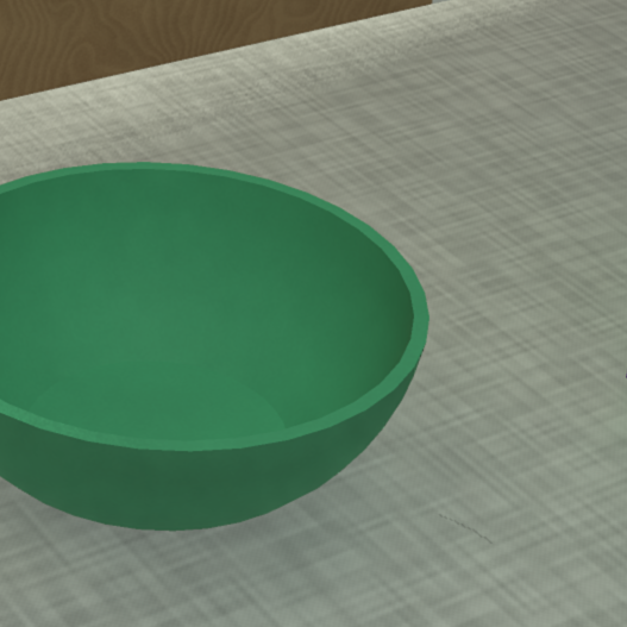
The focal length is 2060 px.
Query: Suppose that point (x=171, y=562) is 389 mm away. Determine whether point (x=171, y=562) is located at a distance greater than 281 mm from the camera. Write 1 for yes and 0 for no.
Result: 1
